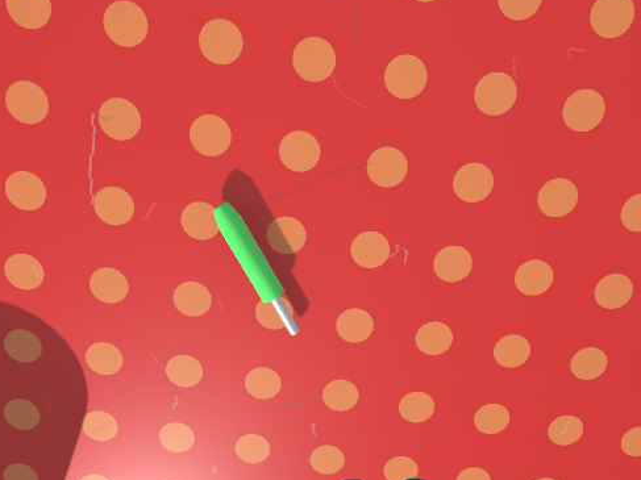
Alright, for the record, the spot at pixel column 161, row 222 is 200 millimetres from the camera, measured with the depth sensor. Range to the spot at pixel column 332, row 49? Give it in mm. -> 180 millimetres
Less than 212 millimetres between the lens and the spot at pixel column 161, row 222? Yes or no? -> yes
